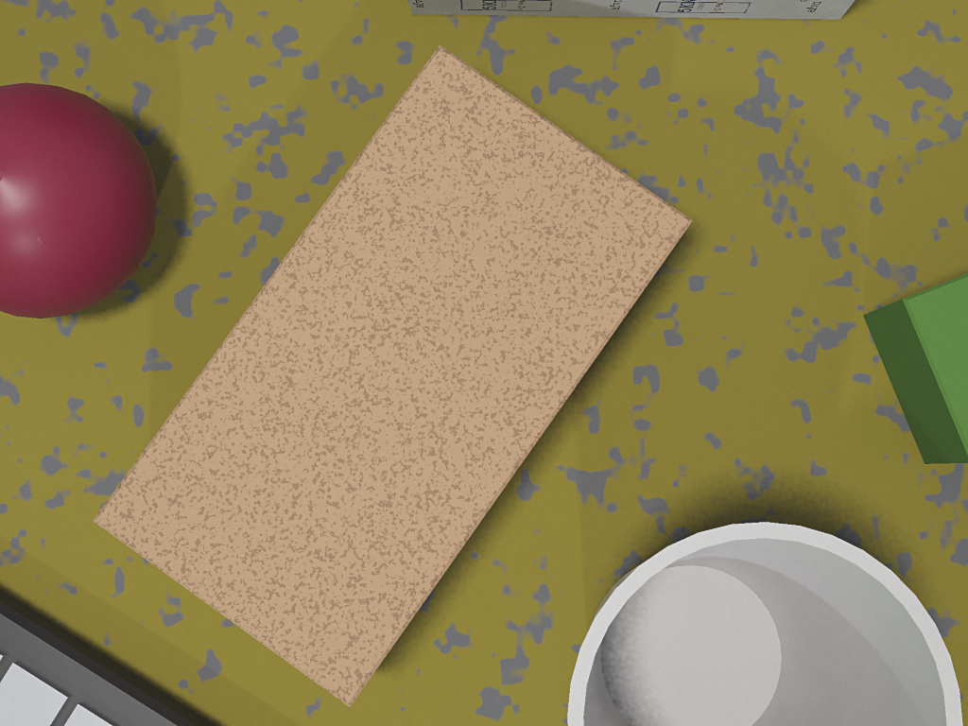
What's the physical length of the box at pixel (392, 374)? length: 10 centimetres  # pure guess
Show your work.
Depth ≈ 30.1 cm
Edges: (221, 614), (565, 132)
Apparent size = √((565 - 221)² + (614 - 132)²) = 592 px
Focal length ≈ 1350 px
Real size = depth · apparent size / focal length = 30.1 · 592 / 1350 = 13.2 cm
